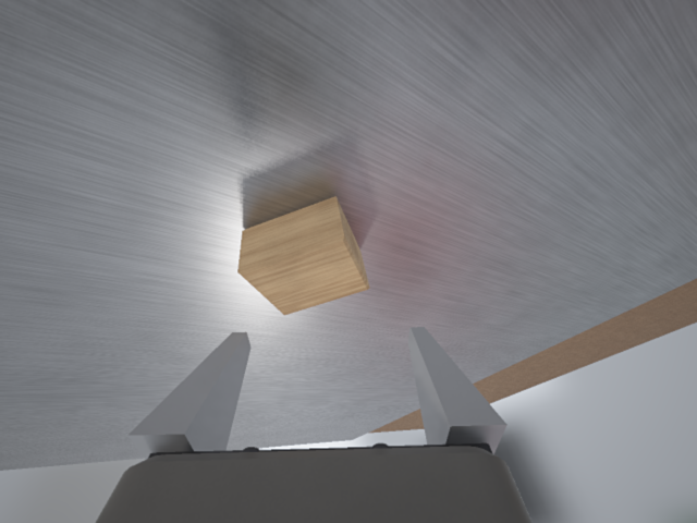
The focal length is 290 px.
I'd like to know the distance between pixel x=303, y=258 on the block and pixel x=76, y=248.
12.5 cm.
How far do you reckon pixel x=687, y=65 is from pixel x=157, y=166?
24.4 cm.
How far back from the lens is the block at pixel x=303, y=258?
14.1 cm.
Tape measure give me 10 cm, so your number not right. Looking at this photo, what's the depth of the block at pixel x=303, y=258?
10 cm.
